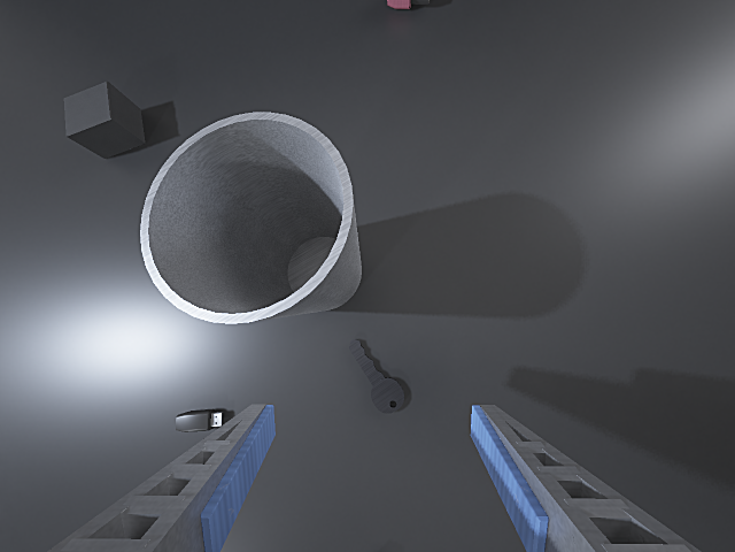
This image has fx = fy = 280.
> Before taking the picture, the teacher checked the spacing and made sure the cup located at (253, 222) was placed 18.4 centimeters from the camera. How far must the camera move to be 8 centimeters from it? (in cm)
10.4 centimeters
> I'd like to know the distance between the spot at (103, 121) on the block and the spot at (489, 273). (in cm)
About 36.6 centimeters
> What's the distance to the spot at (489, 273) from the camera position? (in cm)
About 22 centimeters
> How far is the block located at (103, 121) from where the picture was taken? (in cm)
About 25.5 centimeters
